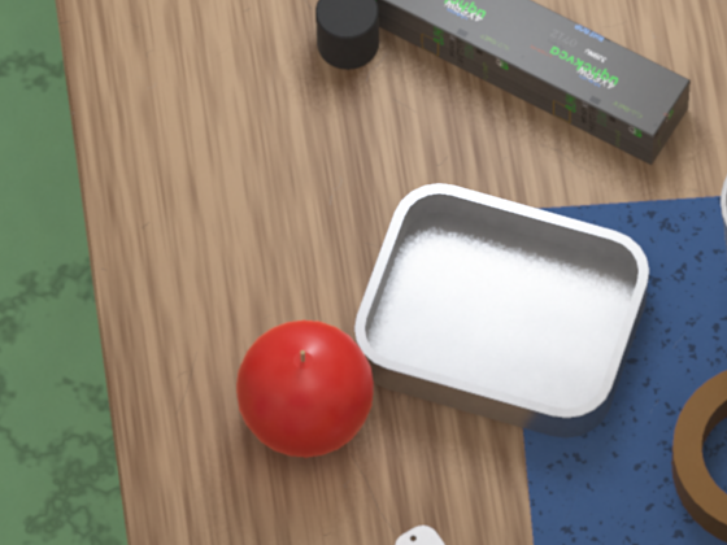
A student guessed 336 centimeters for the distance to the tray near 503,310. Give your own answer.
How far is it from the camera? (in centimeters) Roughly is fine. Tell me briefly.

The camera sees the tray near 503,310 at a depth of 296 centimeters.

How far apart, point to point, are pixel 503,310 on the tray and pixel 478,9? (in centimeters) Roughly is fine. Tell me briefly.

The Euclidean distance from pixel 503,310 on the tray to pixel 478,9 measures 19 centimeters.

